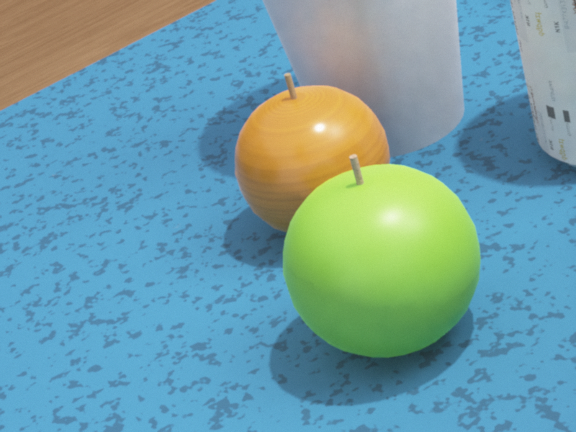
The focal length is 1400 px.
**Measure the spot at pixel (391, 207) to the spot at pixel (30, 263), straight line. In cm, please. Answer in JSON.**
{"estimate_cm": 20.7}

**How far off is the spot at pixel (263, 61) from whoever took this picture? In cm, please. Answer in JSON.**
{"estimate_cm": 70.8}

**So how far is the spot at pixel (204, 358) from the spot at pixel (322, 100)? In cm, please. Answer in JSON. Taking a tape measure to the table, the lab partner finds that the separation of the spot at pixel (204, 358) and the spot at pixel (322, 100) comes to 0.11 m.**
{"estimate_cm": 11}

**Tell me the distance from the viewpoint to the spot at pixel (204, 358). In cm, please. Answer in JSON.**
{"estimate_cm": 51.5}

